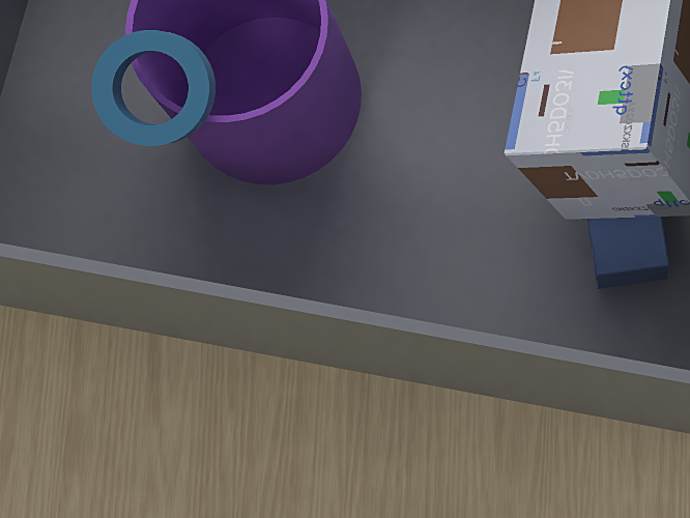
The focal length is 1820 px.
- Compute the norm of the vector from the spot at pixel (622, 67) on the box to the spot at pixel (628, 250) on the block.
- 98 mm
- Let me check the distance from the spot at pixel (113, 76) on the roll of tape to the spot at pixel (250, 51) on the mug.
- 150 mm
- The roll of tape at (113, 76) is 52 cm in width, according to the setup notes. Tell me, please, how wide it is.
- About 52 mm, going by the photo. Is 52 cm a typo?
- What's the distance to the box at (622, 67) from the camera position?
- 813 mm
